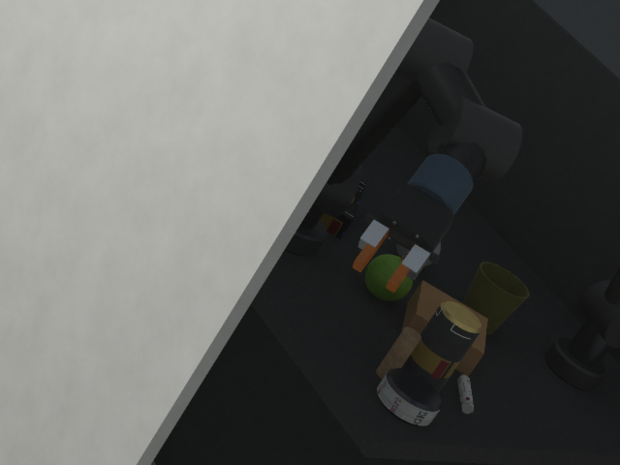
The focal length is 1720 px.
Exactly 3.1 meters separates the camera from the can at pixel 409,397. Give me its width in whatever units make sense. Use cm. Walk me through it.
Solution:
Distance ~ 310.0 cm, as given
Edges: (382, 378), (435, 416)
Size in the image = sqrt((435 - 382)**2 + (416 - 378)**2) = 65 px
Actual size = distance * size in the image / focal length = 310.0 * 65 / 1720 = 11.7 cm
